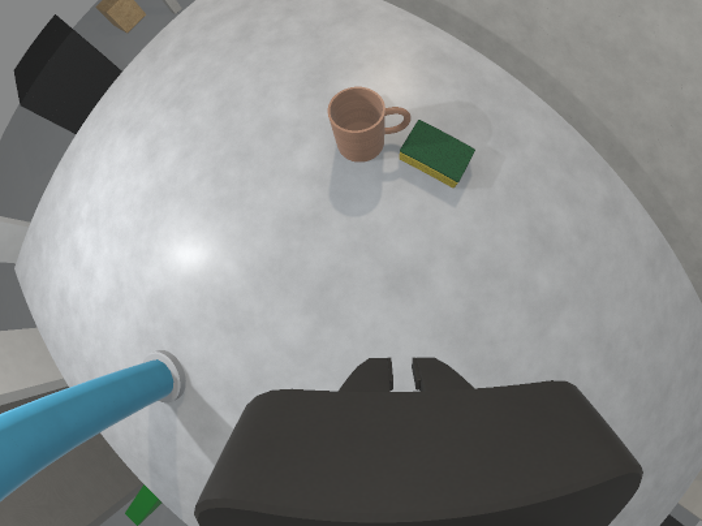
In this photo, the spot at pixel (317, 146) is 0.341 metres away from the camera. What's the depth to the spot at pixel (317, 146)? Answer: 0.341 metres
